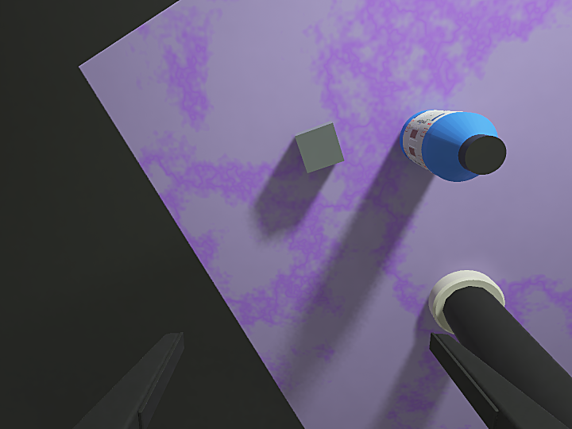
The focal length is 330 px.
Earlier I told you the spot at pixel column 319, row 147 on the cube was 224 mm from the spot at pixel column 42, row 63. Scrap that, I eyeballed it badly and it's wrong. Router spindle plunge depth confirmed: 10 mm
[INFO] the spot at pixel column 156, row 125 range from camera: 411 mm.
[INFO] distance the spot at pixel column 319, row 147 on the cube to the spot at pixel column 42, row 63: 1044 mm.
